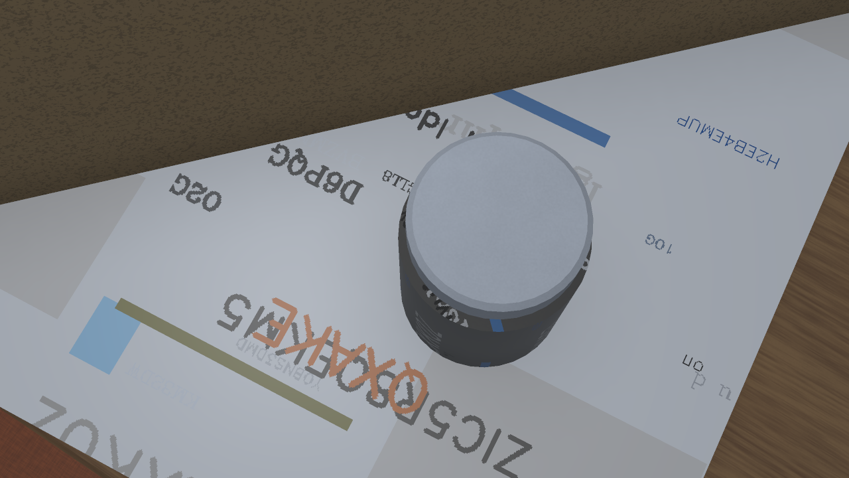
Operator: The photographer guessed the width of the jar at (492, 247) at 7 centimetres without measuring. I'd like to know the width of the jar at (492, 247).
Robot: I'd estimate 6.1 centimetres.
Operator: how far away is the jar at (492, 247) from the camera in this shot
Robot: Estimated at 31.7 centimetres.
